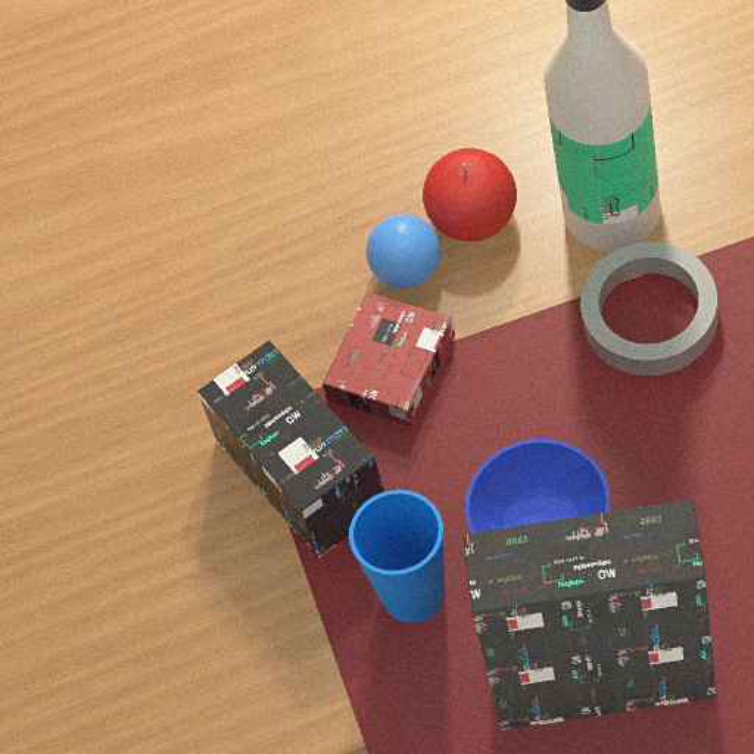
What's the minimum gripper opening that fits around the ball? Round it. 6 centimetres
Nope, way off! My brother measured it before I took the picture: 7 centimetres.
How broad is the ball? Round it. 7 centimetres
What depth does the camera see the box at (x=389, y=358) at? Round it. 288 centimetres
